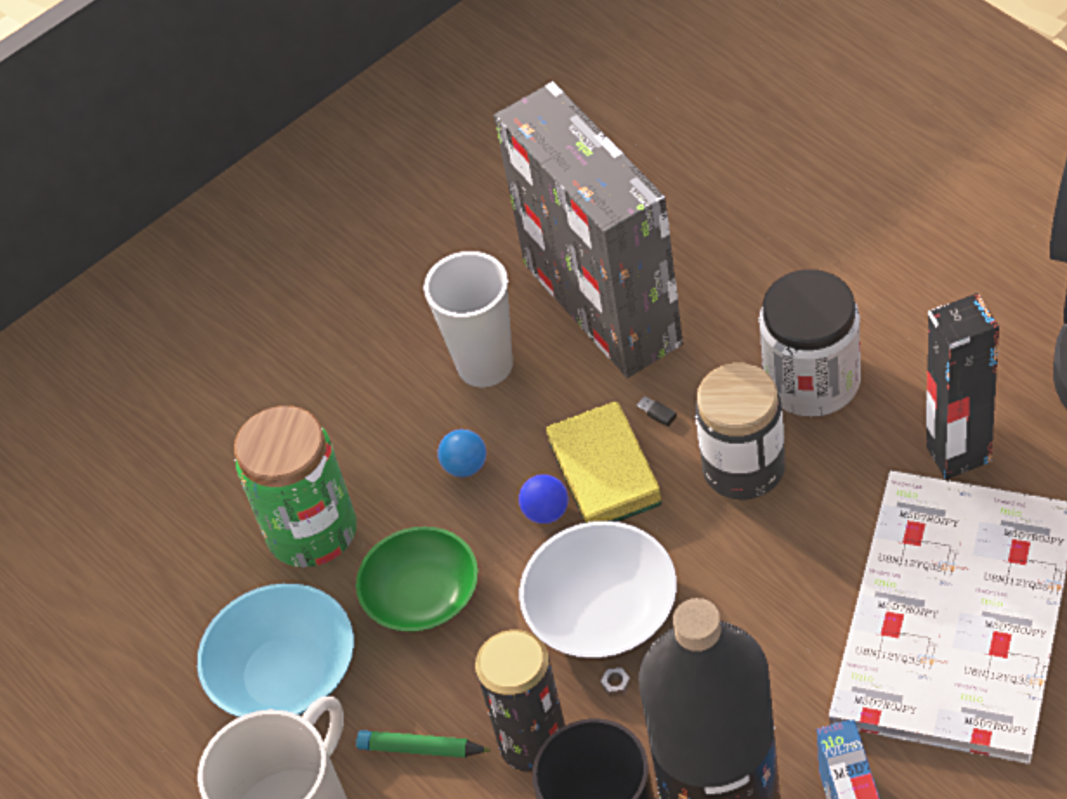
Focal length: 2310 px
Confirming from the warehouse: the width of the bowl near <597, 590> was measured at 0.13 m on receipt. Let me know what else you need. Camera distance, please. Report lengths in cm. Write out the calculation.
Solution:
Actual size ~ 13.0 cm, as given
Opposite edges: (521, 590), (675, 590)
Size in the image = 675 - 521 = 154 px
Depth = focal length * actual size / size in the image = 2310 * 13.0 / 154 = 195.0 cm
